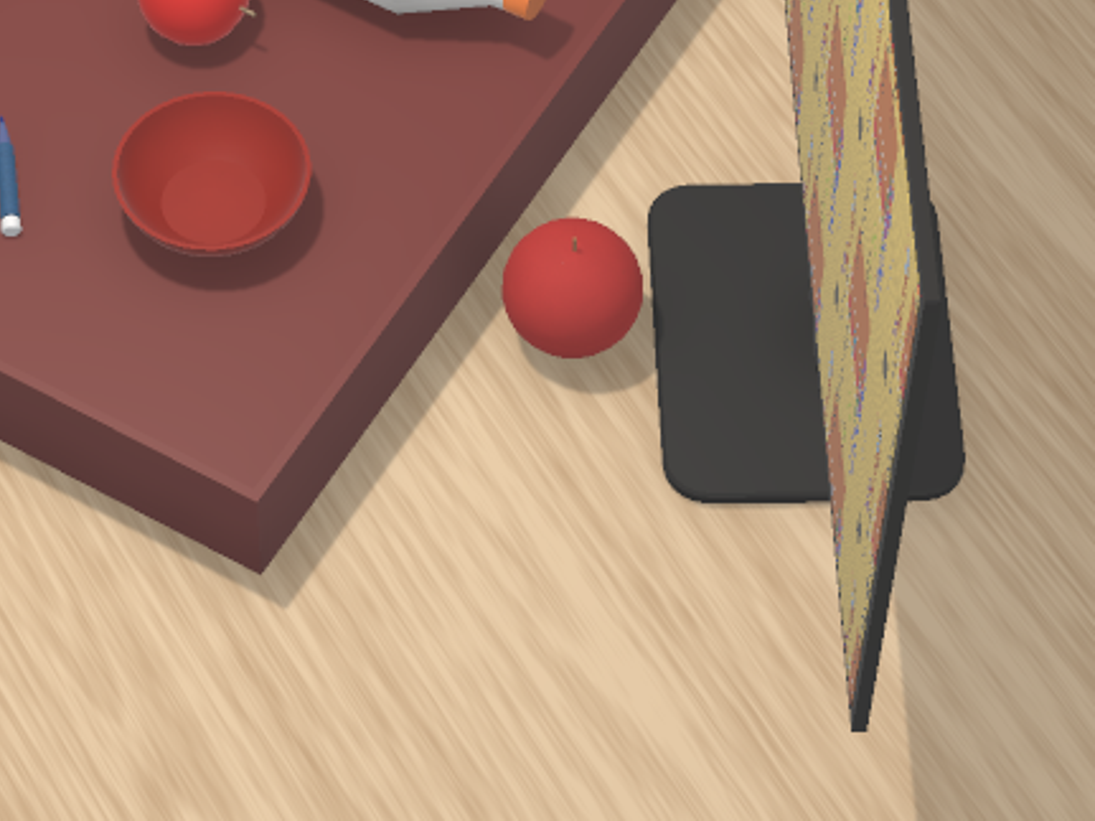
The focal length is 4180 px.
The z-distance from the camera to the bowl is 2.49m.
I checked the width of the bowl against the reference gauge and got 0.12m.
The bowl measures 0.12m across.
